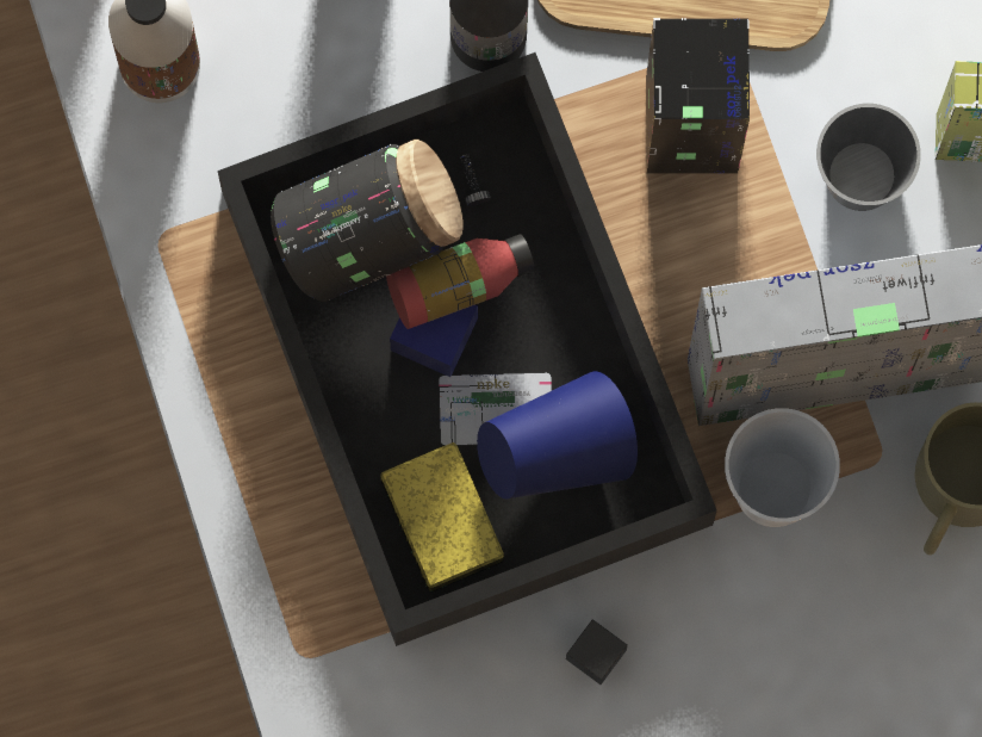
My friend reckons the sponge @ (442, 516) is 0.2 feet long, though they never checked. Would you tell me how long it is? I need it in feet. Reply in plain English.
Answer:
Approximately 0.3 feet.
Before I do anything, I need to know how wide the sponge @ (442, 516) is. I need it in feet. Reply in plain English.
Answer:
That'd be about 0.2 feet.
